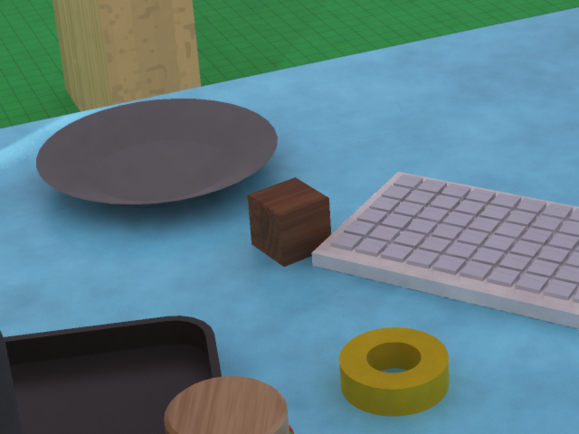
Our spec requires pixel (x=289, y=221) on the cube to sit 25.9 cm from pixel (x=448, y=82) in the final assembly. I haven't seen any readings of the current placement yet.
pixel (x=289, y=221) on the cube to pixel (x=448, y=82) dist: 32.7 cm
